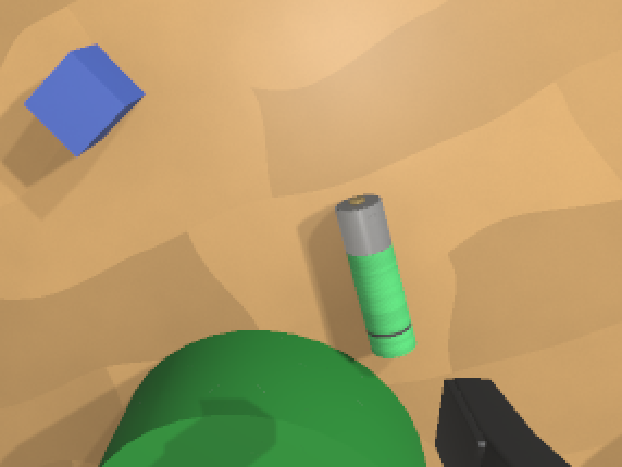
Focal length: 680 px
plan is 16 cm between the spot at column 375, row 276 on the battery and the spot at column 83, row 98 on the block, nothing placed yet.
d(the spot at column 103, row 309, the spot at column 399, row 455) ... 11 cm
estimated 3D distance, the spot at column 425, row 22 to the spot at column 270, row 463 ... 13 cm
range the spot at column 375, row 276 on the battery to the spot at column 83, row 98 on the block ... 10 cm
